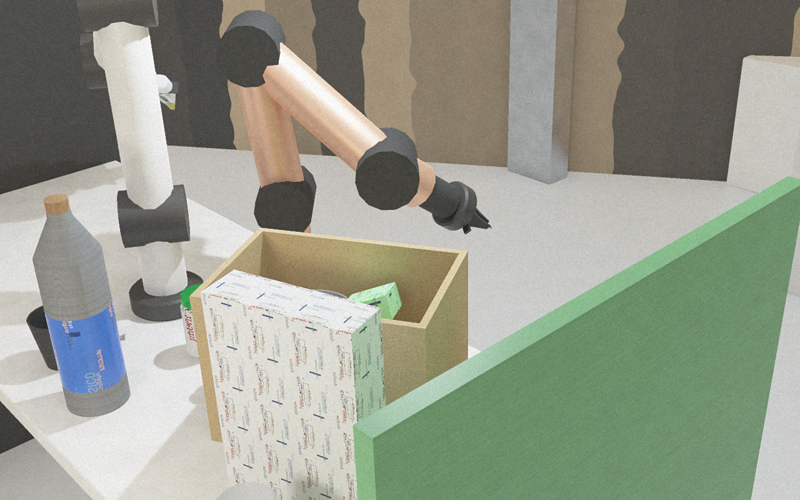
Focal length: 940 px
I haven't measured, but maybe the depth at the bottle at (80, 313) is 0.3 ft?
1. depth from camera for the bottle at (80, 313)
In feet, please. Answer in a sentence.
The range from the camera to the bottle at (80, 313) is 4 ft.
